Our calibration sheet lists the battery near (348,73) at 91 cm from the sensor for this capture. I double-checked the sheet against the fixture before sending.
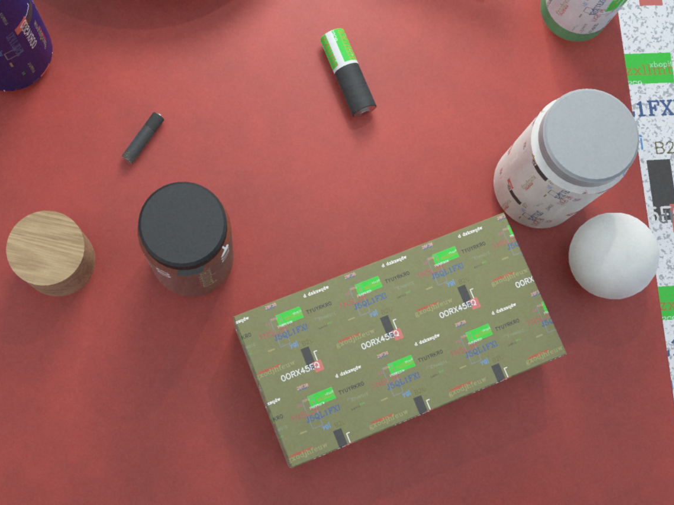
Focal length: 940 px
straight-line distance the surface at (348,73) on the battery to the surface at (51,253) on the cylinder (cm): 32.8
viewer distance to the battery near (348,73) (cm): 91
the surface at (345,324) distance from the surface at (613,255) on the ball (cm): 25
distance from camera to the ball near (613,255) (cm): 84
